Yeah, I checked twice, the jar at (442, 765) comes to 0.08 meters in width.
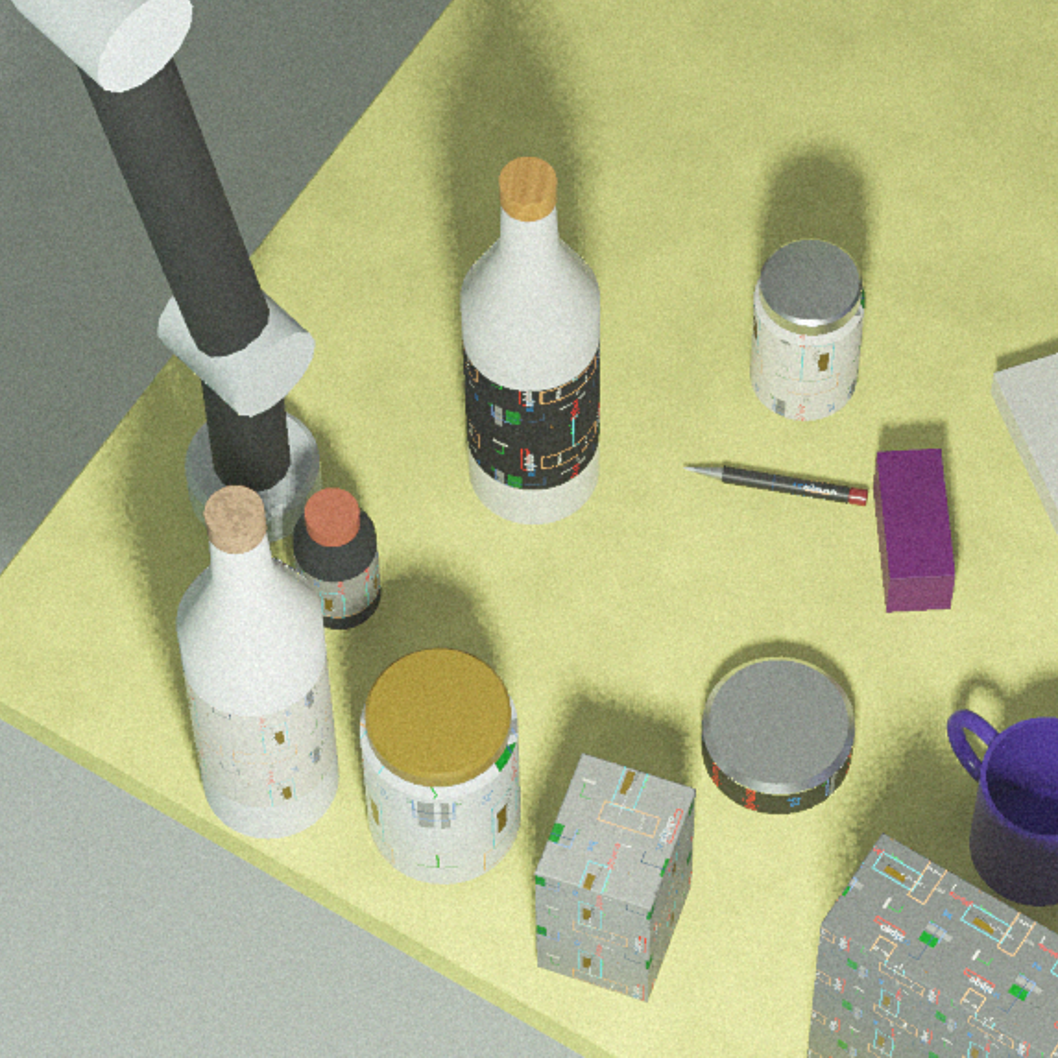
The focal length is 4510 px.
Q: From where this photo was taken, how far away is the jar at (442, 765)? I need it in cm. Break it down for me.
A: True size = 8.0 cm (given)
Opposite edges: (363, 768), (518, 763)
Apparent size = sqrt((518 - 363)^2 + (768 - 763)^2) = 155 px
Depth = focal length * true size / apparent size = 4510 * 8.0 / 155 = 232.8 cm
